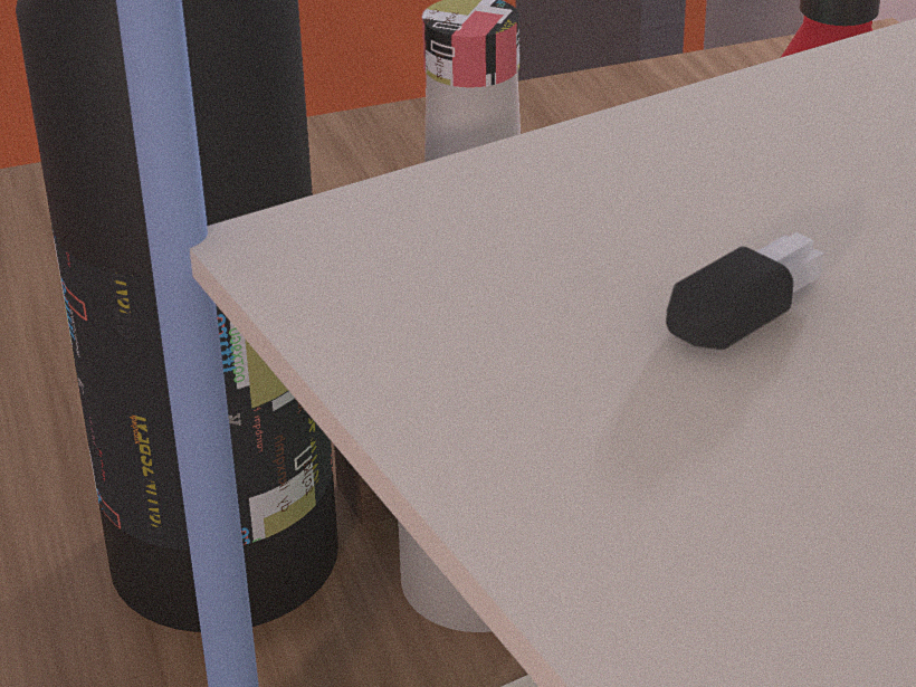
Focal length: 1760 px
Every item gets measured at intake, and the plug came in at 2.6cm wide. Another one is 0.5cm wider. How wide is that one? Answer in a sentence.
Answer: That would be 3.1cm.
